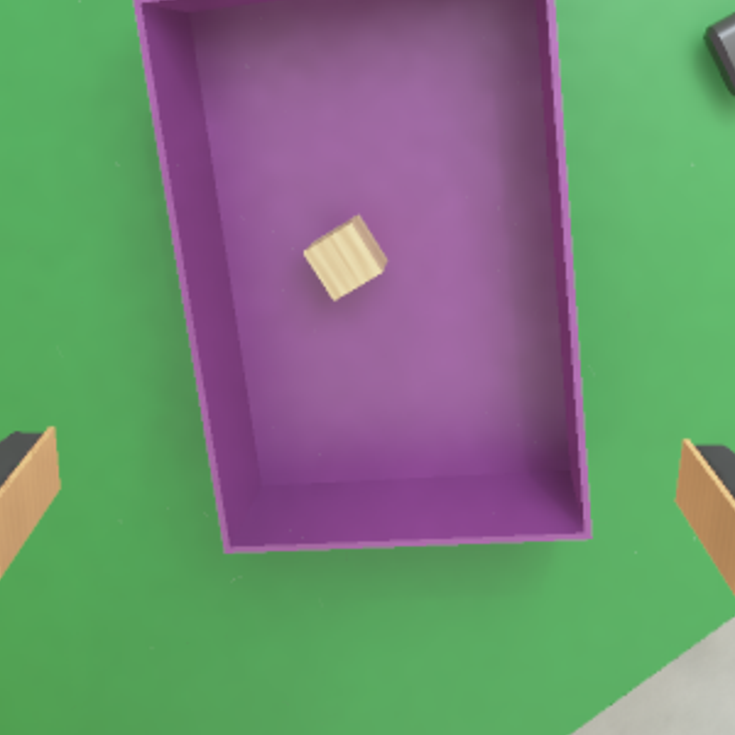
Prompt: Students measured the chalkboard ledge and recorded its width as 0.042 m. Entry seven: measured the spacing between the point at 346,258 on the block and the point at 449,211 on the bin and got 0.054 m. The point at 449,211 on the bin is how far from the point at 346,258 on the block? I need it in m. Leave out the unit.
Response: 0.054

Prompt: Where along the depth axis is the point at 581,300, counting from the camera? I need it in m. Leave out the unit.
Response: 0.412

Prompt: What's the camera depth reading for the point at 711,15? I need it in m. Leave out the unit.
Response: 0.366

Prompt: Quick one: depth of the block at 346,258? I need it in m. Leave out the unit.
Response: 0.389

